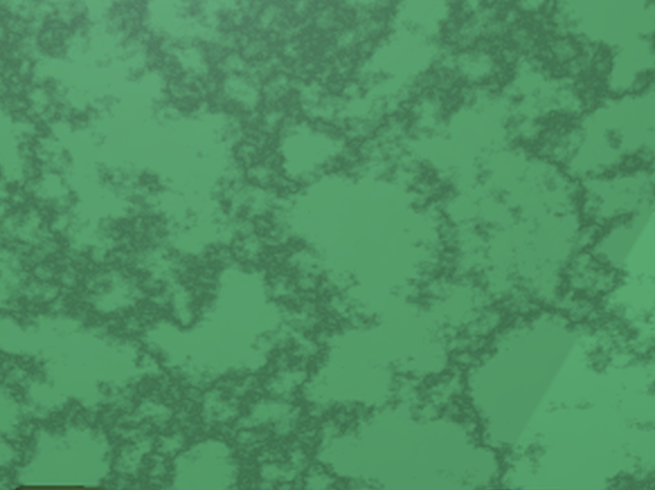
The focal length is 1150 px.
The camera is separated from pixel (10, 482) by 1.87 meters.
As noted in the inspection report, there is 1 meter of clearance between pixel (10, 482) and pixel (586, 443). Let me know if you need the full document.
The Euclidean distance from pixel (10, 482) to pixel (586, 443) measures 1 meter.
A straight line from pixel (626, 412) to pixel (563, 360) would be 0.17 meters long.
